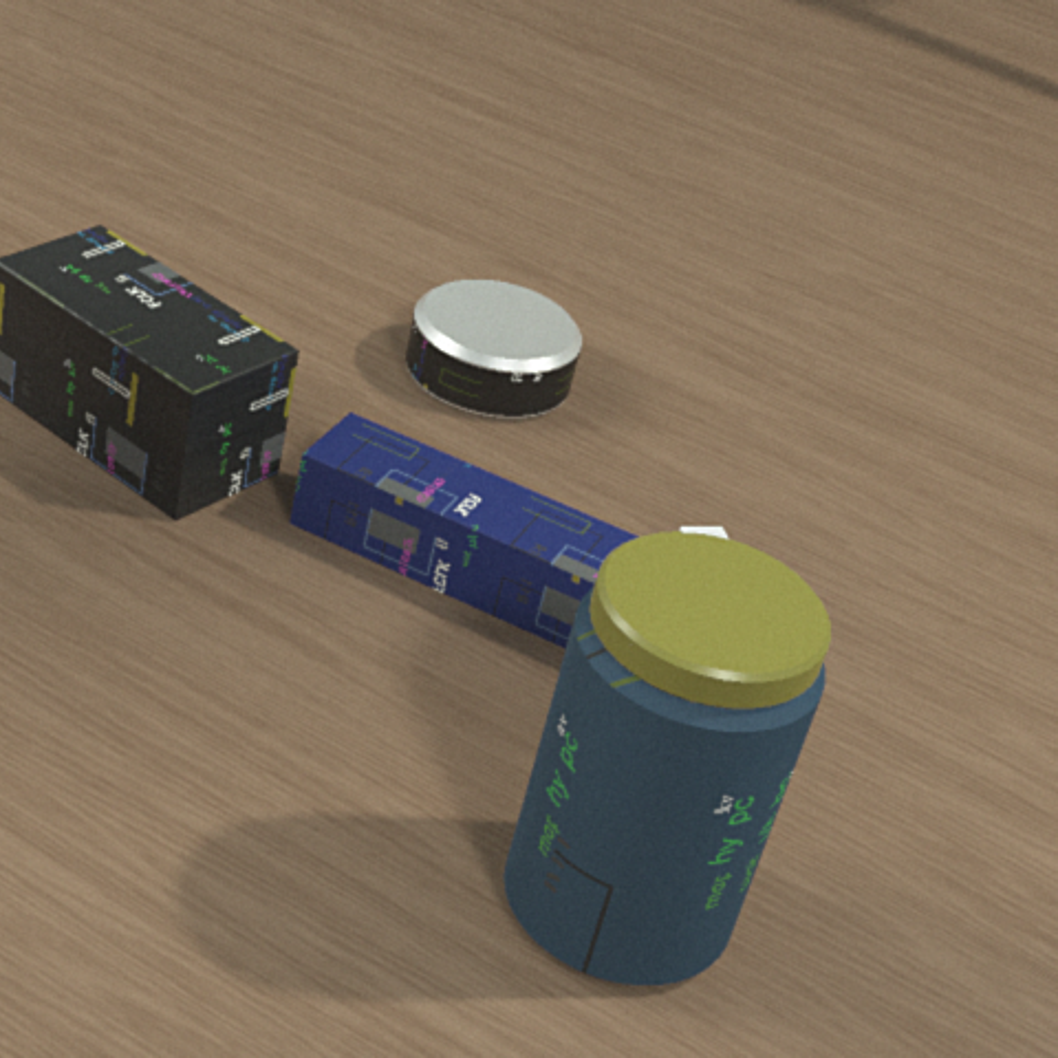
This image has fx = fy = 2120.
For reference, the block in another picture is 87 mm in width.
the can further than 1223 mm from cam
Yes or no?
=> No
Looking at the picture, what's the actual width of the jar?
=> The true width of the jar is 82 mm.
